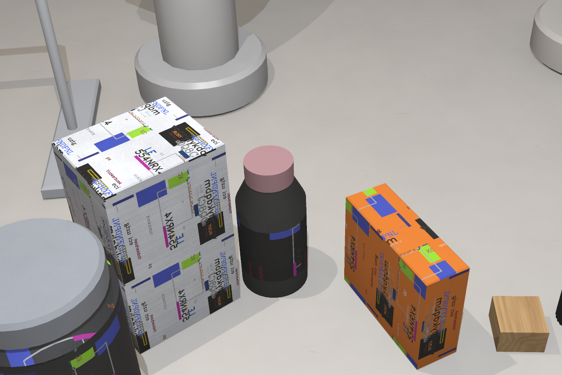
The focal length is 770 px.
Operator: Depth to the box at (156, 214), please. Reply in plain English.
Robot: Roughly 419 mm.
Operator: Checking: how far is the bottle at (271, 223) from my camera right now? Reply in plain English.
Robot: About 461 mm from the camera.
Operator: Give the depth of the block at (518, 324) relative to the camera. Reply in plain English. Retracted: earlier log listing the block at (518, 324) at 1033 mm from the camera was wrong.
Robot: Approximately 454 mm.
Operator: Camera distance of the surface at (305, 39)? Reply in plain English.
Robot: It's roughly 774 mm from the lens.
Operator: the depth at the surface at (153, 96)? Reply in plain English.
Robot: The camera is 668 mm from the surface at (153, 96).
